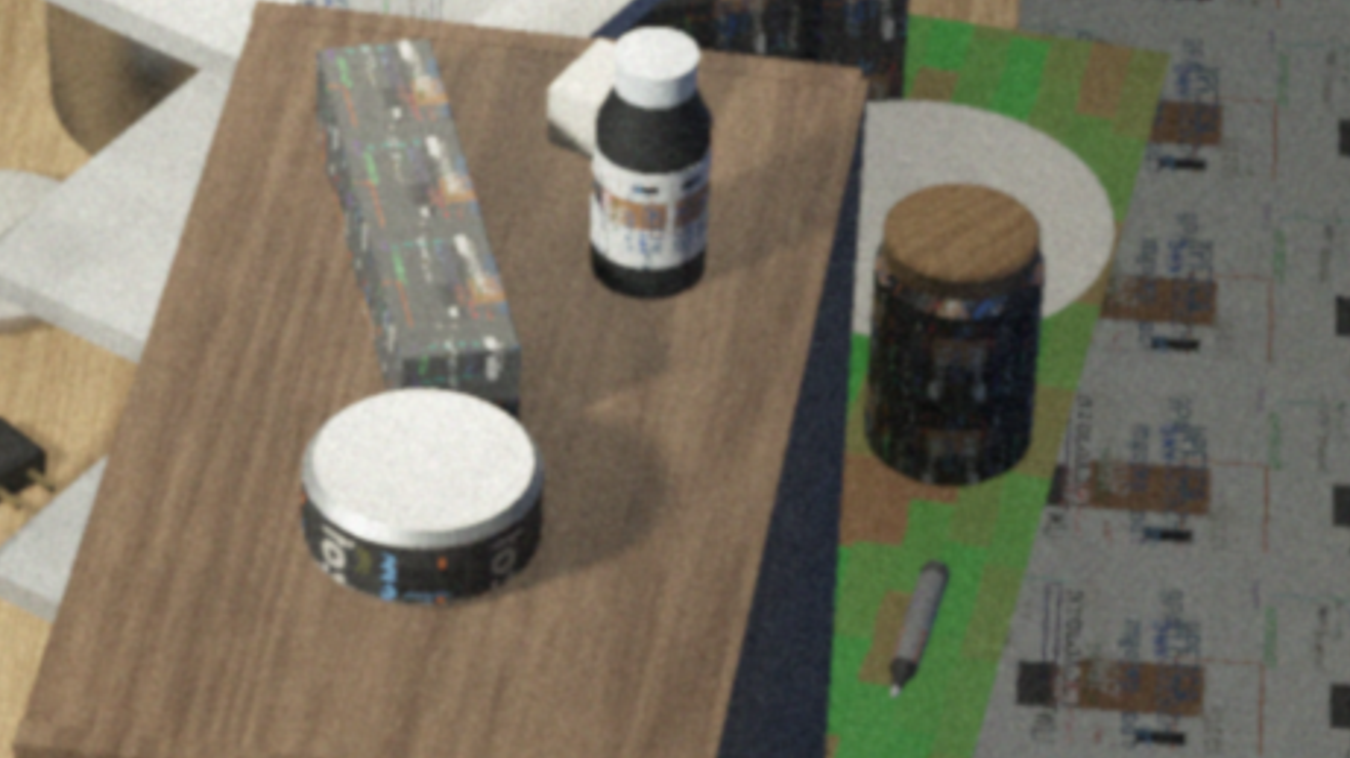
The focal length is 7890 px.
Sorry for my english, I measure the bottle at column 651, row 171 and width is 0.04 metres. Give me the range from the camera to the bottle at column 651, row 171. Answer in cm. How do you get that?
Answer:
Physical size ≈ 4.0 cm (as stated)
Edges: (595, 165), (710, 165)
Size in the image = 710 - 595 = 115 px
Depth = focal length · physical size / size in the image = 7890 · 4.0 / 115 = 274.4 cm
